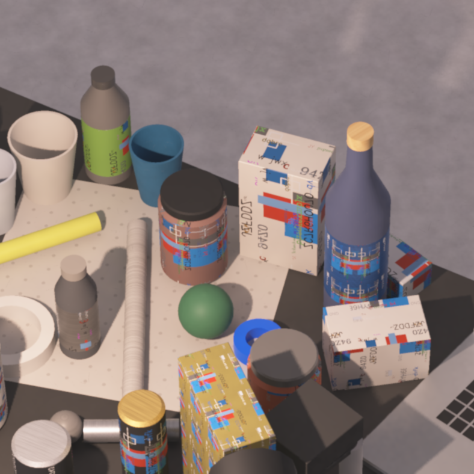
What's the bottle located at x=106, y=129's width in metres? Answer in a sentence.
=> The bottle located at x=106, y=129 measures 0.06 m across.
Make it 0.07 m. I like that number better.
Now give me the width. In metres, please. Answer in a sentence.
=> Width-wise, the bottle located at x=106, y=129 comes in at 0.06 m.
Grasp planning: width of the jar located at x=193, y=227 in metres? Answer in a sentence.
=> Edge to edge, the jar located at x=193, y=227 spans 0.08 m.
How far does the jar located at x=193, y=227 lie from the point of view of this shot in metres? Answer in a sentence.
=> The jar located at x=193, y=227 sits 3.17 m from the camera.
